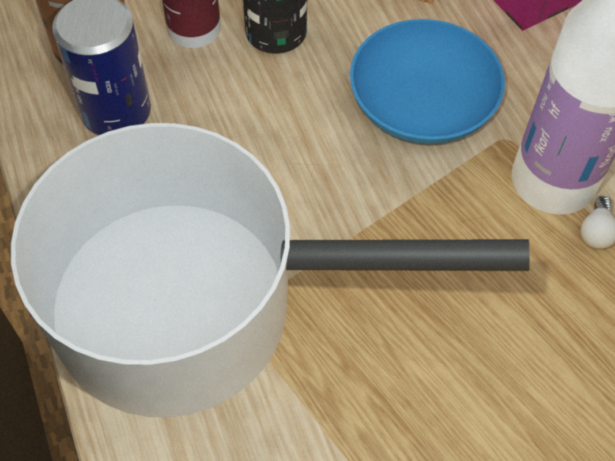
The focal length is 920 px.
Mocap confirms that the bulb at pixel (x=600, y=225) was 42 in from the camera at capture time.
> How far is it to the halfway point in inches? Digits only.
21
